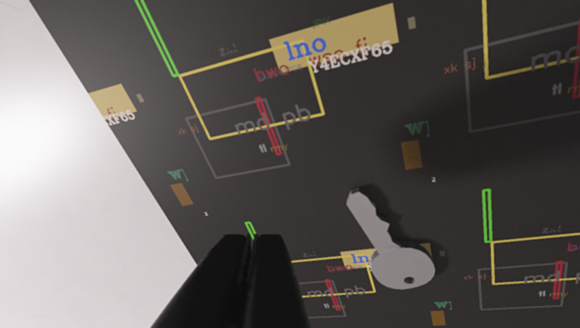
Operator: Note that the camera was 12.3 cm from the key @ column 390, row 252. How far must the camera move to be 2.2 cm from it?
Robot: 10.1 cm
